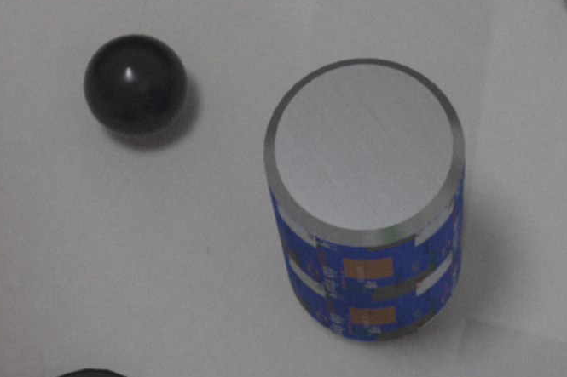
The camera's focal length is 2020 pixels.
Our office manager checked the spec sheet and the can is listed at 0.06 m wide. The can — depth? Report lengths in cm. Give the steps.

Real span: about 6.0 cm (your figure)
Opposite edges: (271, 199), (463, 199)
Span in pixels = 463 - 271 = 192 px
Depth = focal length * real span / span in pixels = 2020 * 6.0 / 192 = 63.1 cm
